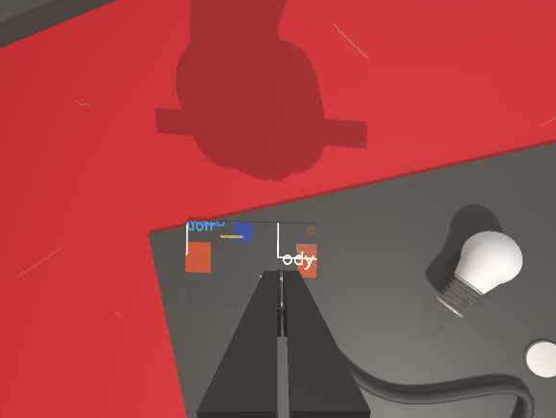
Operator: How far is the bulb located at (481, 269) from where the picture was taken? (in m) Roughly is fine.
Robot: 0.18
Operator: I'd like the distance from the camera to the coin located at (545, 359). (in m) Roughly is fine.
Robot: 0.19
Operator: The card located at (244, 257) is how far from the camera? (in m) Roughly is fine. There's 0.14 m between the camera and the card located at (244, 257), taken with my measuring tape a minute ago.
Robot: 0.14
